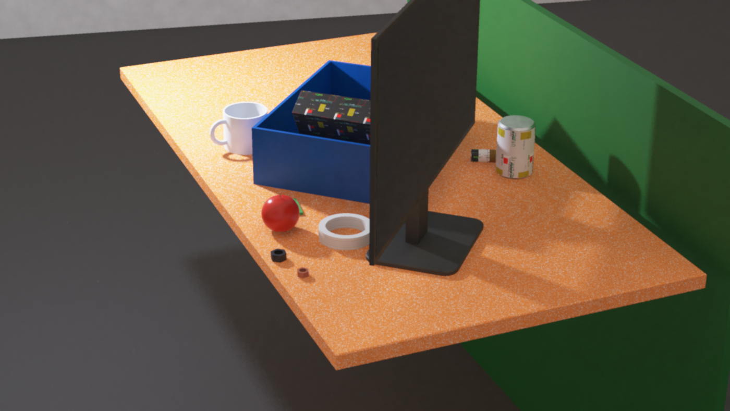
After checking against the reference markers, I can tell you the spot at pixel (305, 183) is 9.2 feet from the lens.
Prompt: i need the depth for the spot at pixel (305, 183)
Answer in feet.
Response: That's 9.2 feet.

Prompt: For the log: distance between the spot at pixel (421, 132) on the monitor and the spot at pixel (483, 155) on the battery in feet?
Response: It comes to 1.6 feet.

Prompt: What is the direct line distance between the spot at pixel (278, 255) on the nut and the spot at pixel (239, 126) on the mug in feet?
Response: 1.6 feet

